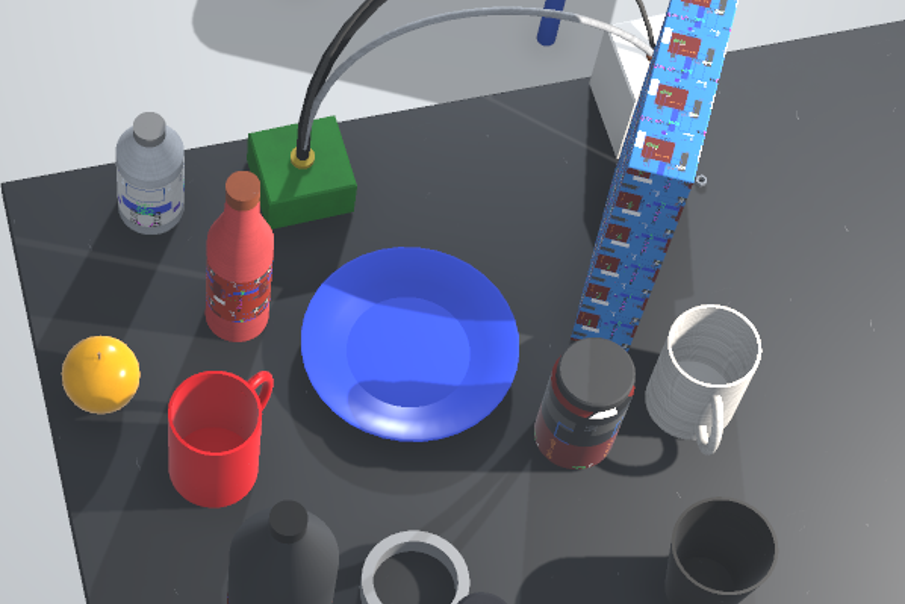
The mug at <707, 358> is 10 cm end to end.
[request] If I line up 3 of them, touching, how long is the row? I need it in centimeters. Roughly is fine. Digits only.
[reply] 30
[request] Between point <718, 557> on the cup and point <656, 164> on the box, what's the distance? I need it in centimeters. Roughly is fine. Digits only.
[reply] 30
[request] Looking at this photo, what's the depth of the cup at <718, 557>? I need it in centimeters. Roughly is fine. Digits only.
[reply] 167
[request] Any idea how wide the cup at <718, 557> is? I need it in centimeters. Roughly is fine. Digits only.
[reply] 9
